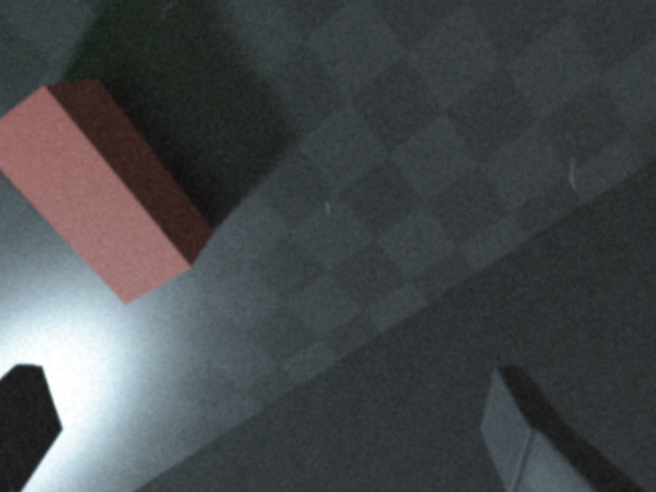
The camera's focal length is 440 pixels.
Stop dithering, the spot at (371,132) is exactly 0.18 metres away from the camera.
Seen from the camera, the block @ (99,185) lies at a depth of 0.15 metres.
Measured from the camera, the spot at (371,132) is 0.18 metres away.
